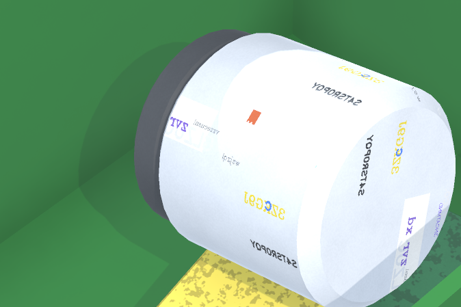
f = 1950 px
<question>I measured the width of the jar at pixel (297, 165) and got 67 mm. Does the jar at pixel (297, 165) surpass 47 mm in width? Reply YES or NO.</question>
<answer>YES.</answer>
